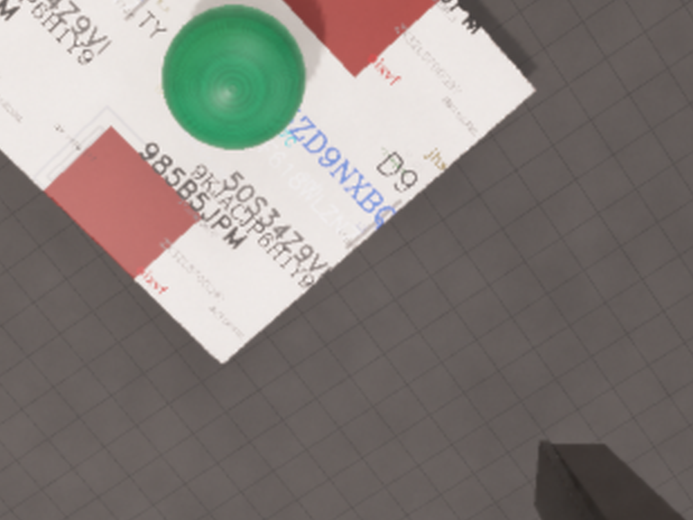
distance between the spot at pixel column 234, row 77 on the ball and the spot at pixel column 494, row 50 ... 14 centimetres.
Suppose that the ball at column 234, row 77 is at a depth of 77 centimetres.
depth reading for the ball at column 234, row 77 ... 77 centimetres.
